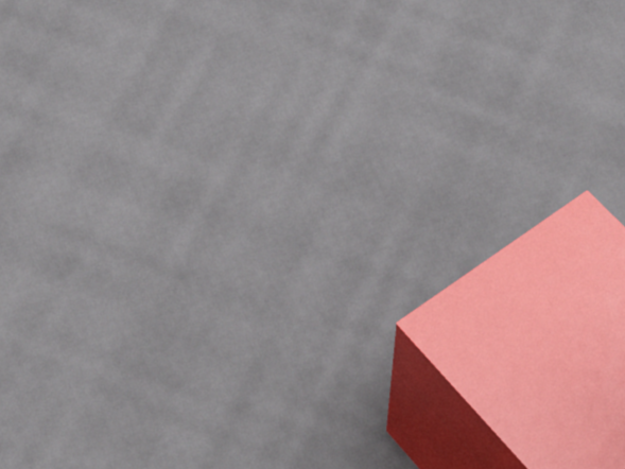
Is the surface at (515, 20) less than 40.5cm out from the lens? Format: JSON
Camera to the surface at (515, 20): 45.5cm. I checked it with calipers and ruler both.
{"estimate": false}
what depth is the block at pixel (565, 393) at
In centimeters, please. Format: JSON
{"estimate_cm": 34.9}
